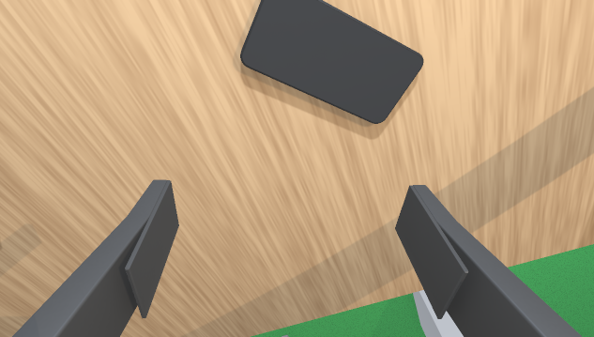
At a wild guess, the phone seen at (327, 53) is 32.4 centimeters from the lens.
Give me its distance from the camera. 24.6 centimeters
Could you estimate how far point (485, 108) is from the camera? 30.2 centimeters
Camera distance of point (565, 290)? 199.1 centimeters
